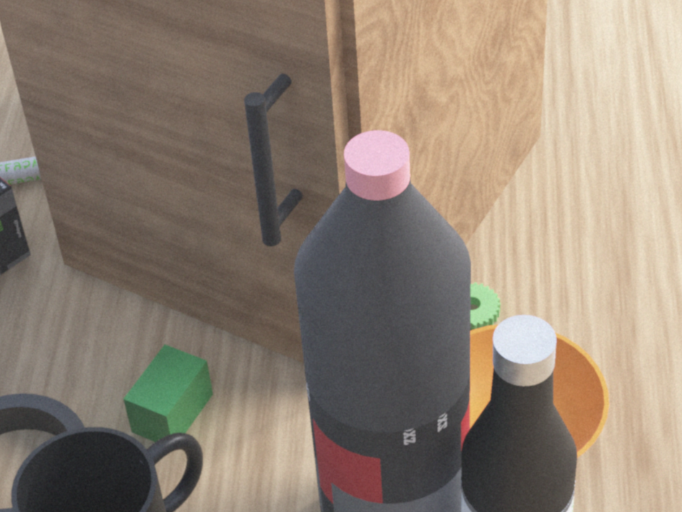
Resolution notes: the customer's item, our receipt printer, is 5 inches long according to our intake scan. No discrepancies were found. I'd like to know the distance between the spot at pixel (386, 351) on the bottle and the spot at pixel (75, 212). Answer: Looks like 14 inches.
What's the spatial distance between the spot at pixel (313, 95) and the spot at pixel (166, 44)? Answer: Close to 4 inches.
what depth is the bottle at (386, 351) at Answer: The depth is 31 inches.
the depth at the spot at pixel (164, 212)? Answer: 40 inches, roughly.
